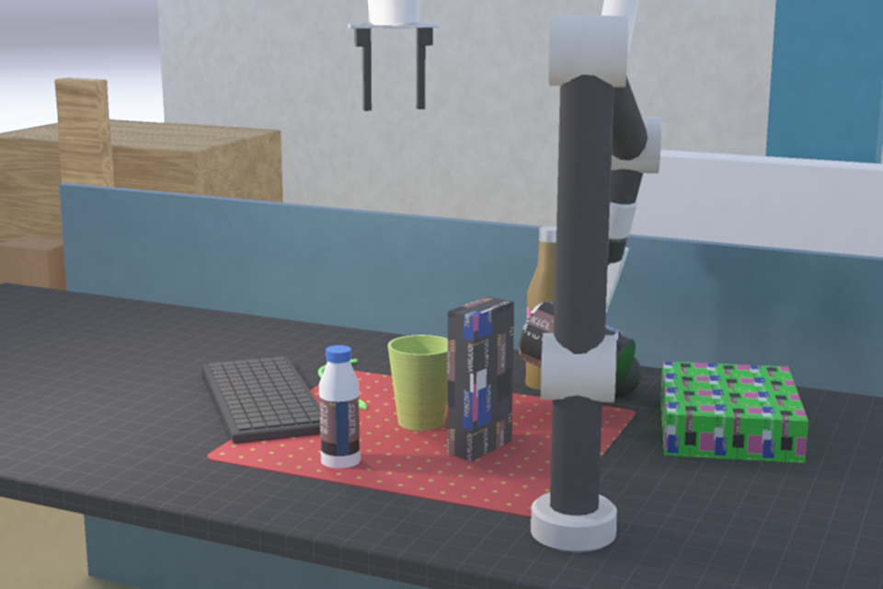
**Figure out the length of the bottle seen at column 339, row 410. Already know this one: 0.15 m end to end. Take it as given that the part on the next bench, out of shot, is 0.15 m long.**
0.15 m

